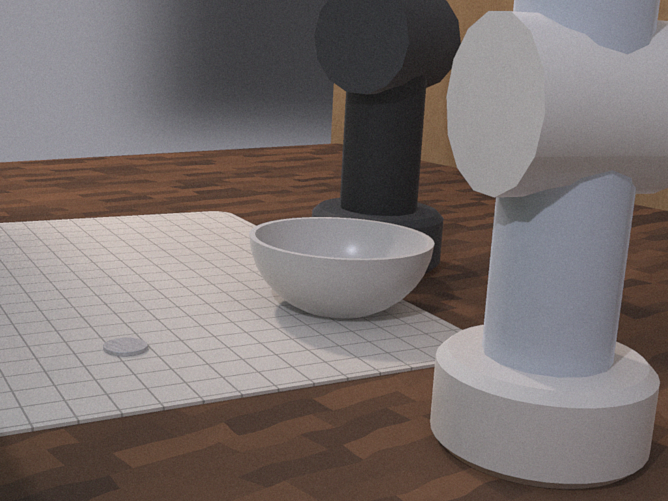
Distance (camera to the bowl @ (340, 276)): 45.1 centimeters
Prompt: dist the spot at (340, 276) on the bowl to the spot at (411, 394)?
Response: 8.1 centimeters

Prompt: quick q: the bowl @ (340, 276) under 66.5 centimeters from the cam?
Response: yes

